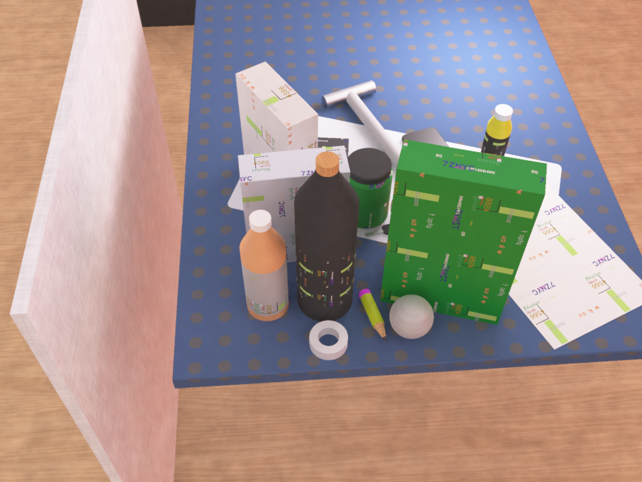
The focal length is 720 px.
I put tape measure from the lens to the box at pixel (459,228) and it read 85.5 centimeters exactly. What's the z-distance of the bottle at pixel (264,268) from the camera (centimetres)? 89.6 centimeters
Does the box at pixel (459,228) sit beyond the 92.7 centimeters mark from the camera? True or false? False
